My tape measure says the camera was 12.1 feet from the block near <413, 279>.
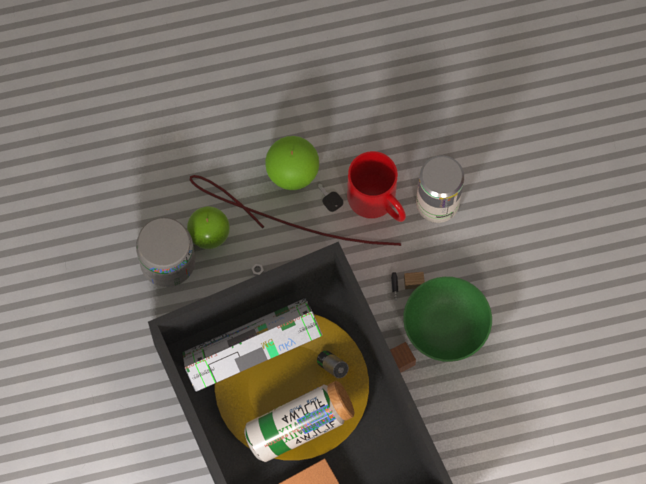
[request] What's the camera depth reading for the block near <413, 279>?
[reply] 12.1 feet
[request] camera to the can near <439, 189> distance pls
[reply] ~11.9 feet
